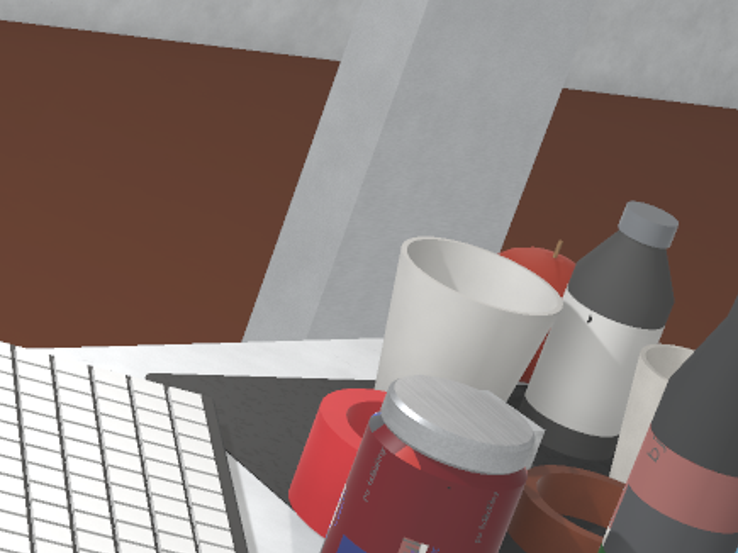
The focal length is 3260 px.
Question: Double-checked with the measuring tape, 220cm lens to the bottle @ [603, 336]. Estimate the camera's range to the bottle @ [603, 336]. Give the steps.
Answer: Depth = 220.0 cm (given)
No estimate is needed, so the answer is 220.0 cm.
